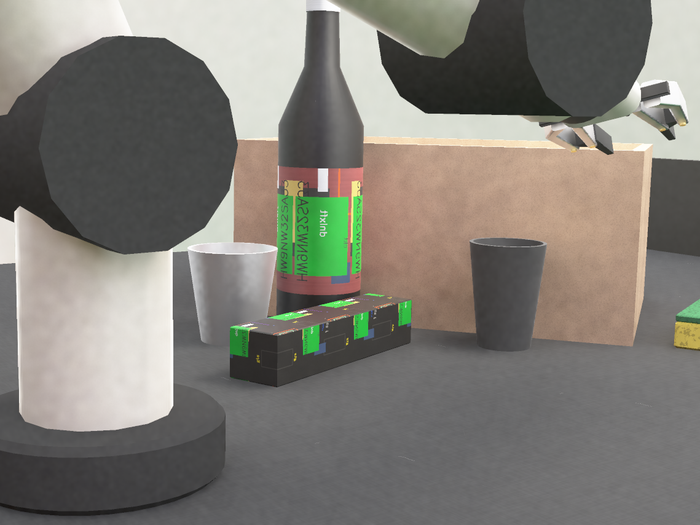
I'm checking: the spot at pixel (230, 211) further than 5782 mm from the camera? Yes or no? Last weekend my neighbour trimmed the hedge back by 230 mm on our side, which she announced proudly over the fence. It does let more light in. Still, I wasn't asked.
No

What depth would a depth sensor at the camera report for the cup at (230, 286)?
~866 mm

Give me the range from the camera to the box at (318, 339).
~790 mm

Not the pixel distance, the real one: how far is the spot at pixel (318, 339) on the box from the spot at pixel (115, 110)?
~337 mm

